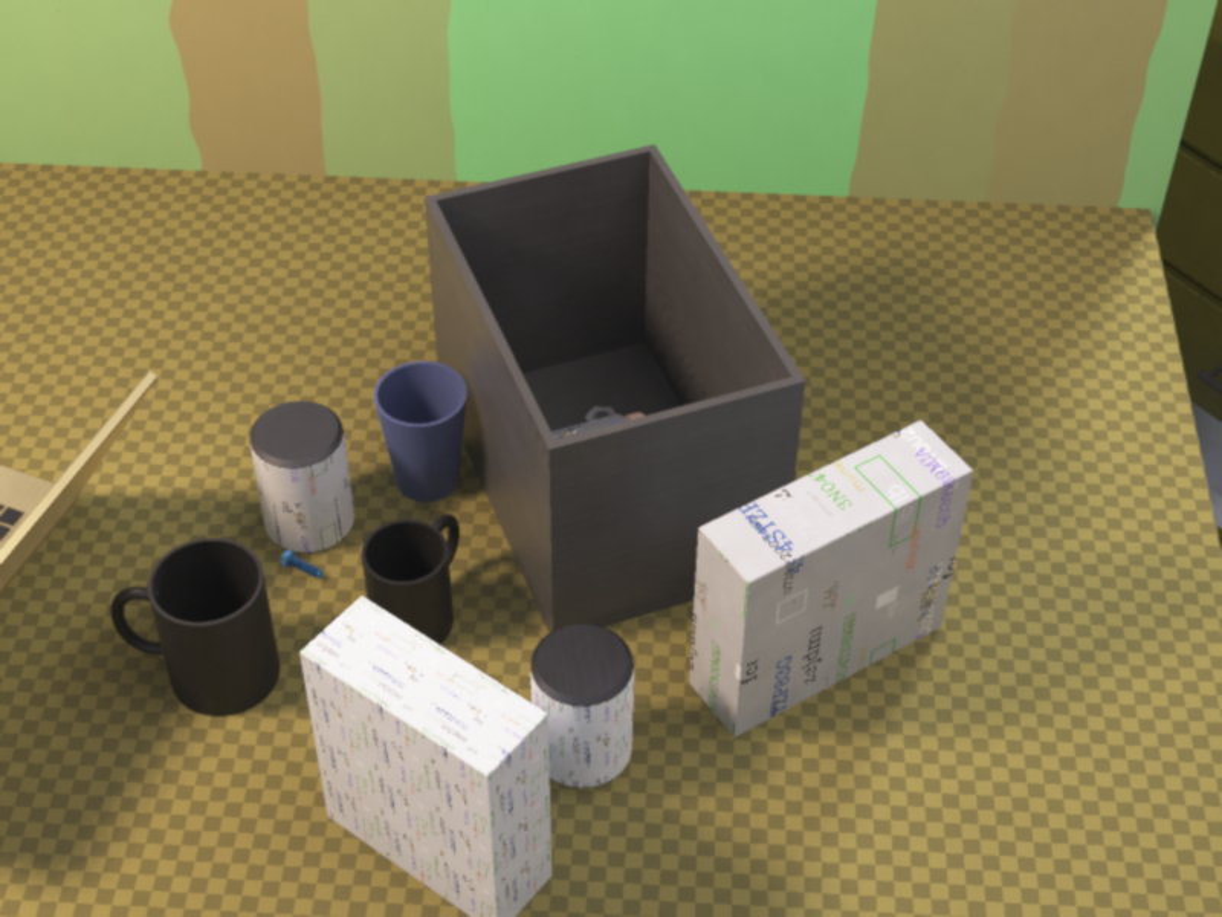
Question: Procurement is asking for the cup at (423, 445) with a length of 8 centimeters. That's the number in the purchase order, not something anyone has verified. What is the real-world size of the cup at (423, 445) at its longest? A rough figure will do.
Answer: Approximately 12 centimeters.

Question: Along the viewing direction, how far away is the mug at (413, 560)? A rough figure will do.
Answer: Approximately 158 centimeters.

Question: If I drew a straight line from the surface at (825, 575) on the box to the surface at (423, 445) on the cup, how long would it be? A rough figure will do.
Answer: Approximately 37 centimeters.

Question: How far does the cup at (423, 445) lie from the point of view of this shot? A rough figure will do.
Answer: Approximately 161 centimeters.

